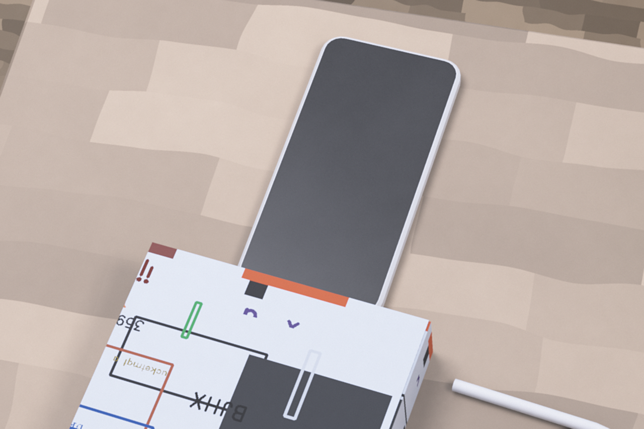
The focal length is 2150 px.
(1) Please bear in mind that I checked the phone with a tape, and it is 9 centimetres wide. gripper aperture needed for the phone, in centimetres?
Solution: 9
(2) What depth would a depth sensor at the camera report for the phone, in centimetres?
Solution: 129.1
